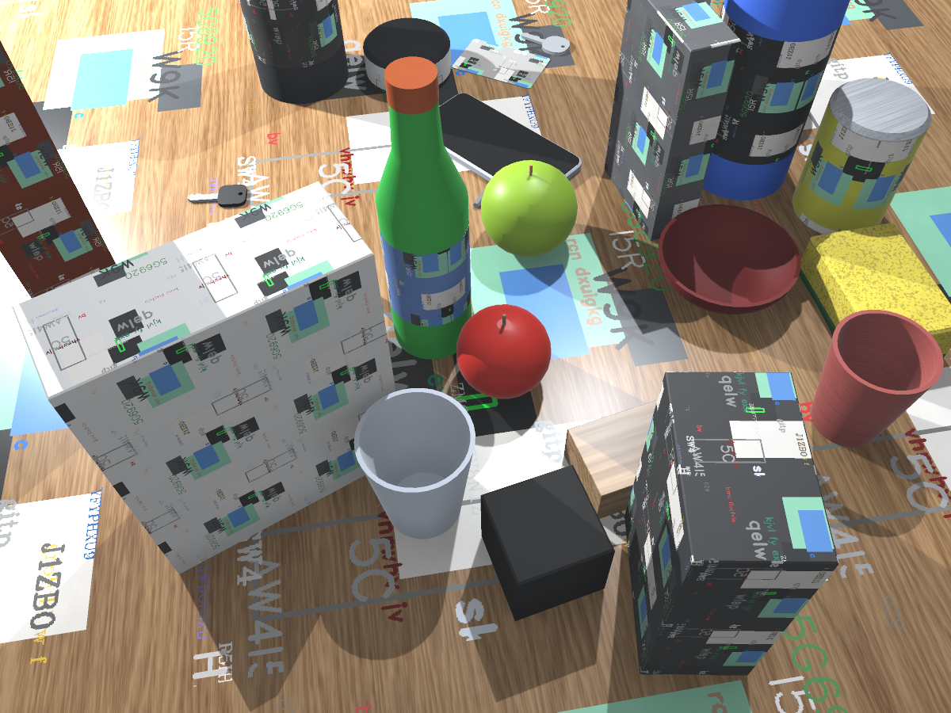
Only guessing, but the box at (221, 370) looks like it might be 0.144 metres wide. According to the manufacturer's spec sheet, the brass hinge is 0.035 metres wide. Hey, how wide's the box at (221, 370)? Just about 0.165 metres.
